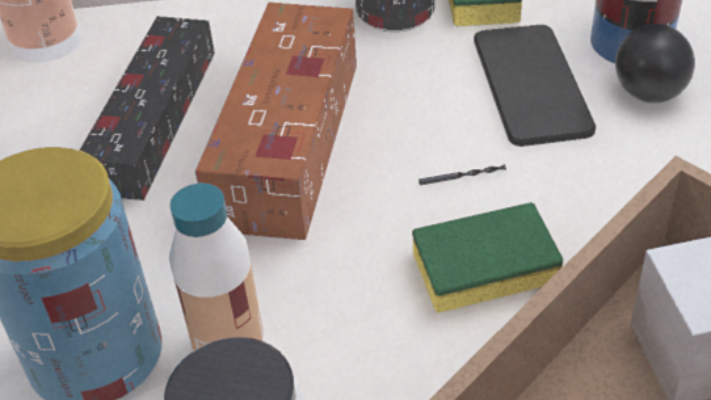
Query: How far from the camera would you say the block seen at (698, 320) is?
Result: 23.2 in.
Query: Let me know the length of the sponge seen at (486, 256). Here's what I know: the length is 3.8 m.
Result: That 3.8 m doesn't fit this picture. I'd estimate 3.8 in.
